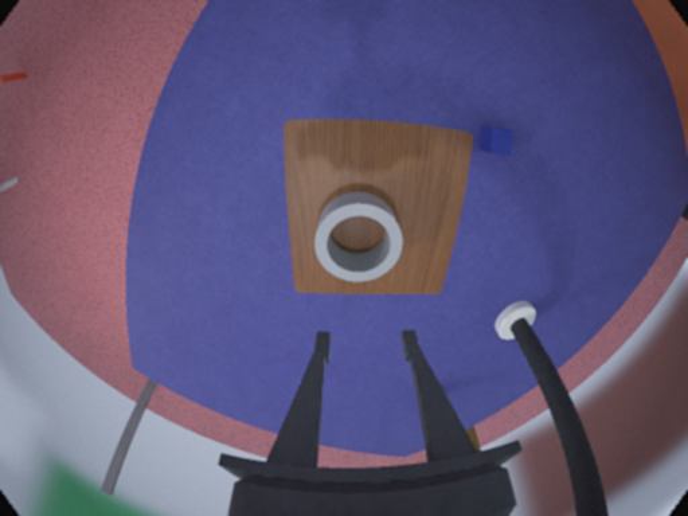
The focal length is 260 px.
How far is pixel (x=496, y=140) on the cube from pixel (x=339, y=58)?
20.6 cm.
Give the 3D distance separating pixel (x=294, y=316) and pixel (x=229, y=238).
17.2 cm.
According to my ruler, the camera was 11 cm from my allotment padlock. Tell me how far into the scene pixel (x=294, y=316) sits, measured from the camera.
42.9 cm.
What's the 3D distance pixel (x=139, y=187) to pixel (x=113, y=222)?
141.9 cm.
